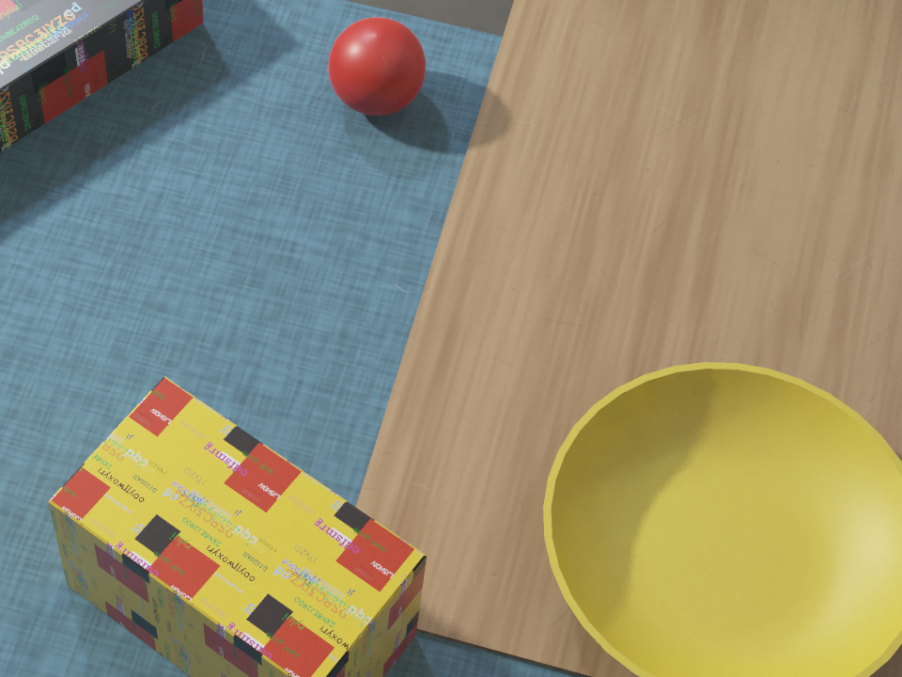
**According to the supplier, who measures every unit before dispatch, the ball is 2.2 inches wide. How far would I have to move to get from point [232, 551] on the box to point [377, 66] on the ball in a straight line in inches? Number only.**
13.4

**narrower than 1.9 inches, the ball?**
no

